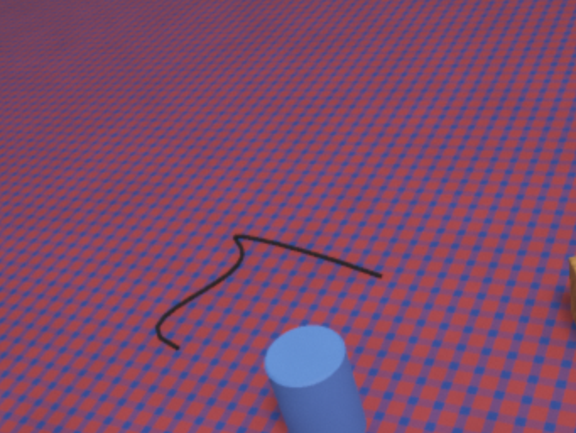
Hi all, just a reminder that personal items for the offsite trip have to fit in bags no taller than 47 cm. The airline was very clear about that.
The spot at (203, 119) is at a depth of 84.3 cm.
